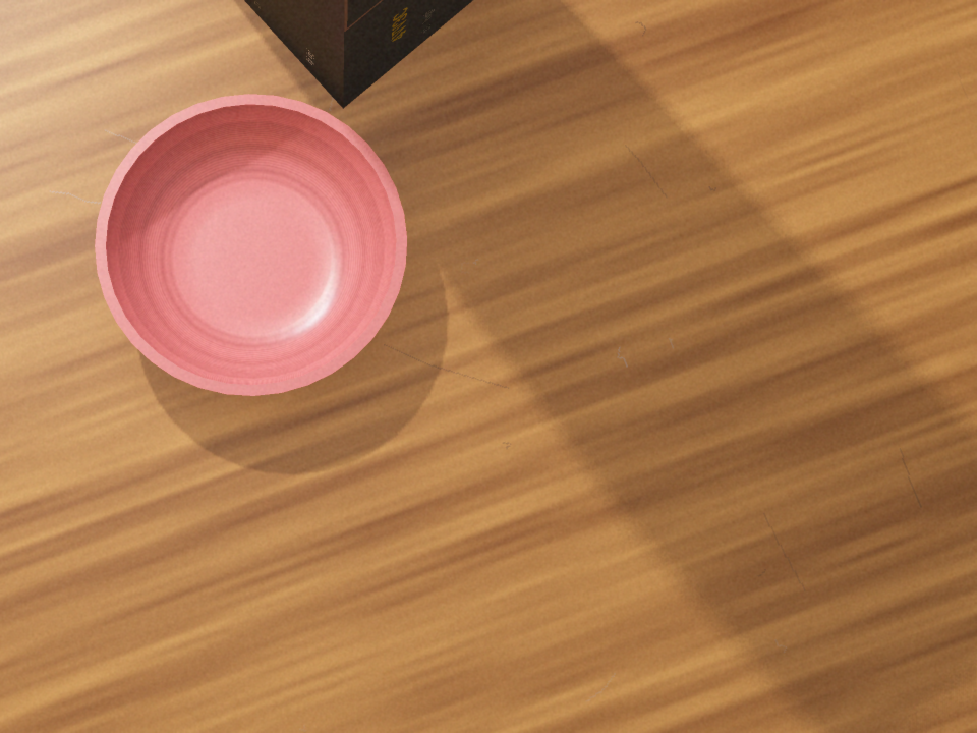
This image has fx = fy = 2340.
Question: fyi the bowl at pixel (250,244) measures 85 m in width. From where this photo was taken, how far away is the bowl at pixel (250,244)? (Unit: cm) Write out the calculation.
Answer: 85 m can't be right, so I'll go by the picture.
Real size ≈ 8.5 cm
Opposite edges: (142, 353), (359, 136)
Size in the image = √((359 − 142)² + (353 − 136)²) = 307 px
Depth = focal length × real size ÷ size in the image = 2340 × 8.5 ÷ 307 = 64.8 cm
